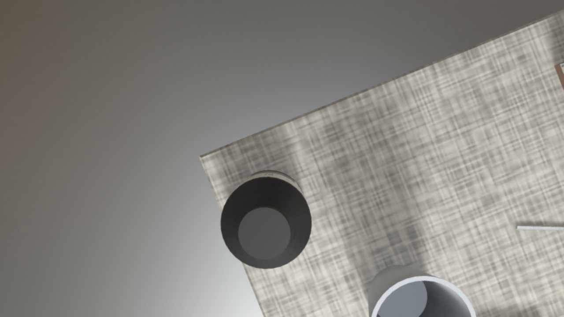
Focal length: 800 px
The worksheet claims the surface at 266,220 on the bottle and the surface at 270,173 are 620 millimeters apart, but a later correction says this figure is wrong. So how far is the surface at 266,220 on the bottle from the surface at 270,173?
About 120 millimeters
